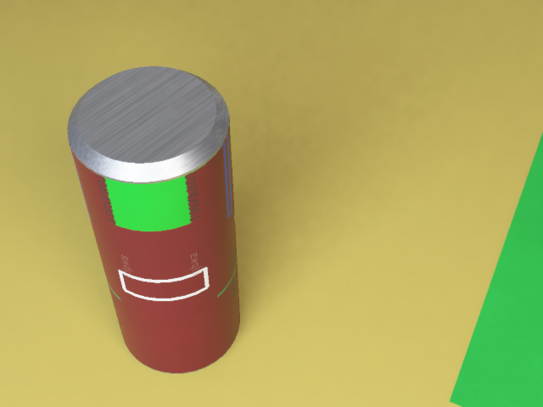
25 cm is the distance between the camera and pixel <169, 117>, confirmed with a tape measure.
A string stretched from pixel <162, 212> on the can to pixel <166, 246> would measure 1.8 cm.
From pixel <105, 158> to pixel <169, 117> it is 2.4 cm.
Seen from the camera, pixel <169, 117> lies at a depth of 25 cm.
